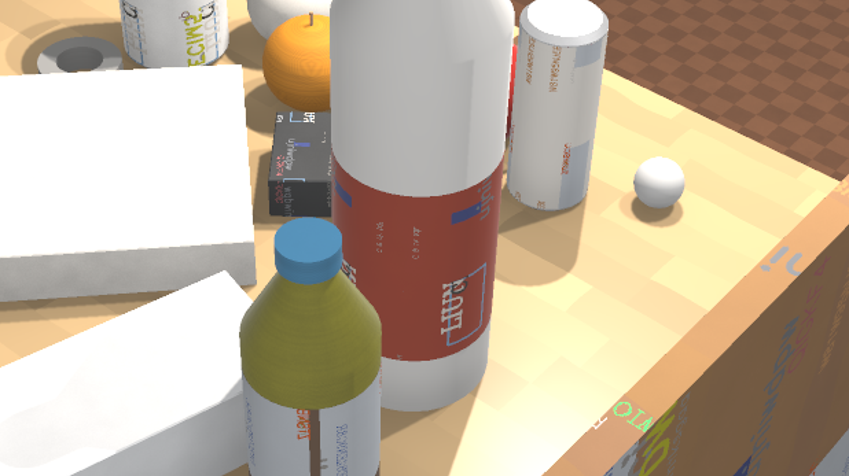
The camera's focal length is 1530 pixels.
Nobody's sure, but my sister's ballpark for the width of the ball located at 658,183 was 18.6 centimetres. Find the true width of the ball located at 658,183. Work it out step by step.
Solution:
Distance ≈ 96.8 cm
Edge pixels: (634, 183), (684, 183)
Span in pixels = 684 - 634 = 50 px
True span = distance · span in pixels / focal length = 96.8 · 50 / 1530 = 3.2 cm
